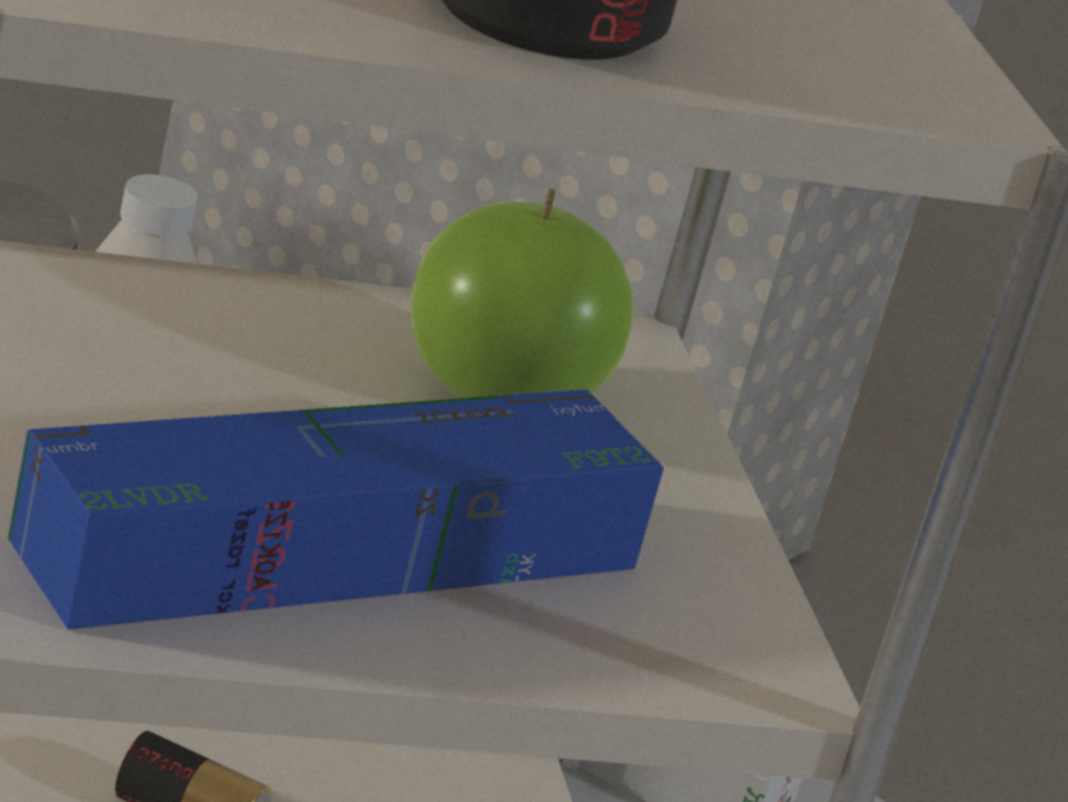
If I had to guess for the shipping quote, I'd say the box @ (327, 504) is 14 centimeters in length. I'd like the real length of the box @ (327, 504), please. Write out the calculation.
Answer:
Distance from the camera ≈ 90.0 cm
Edges: (8, 532), (658, 485)
Span in the image = √((658 − 8)² + (532 − 485)²) = 652 px
Focal length ≈ 3060 px
Physical span = distance from the camera × span in the image ÷ focal length = 90.0 × 652 ÷ 3060 = 19.2 cm
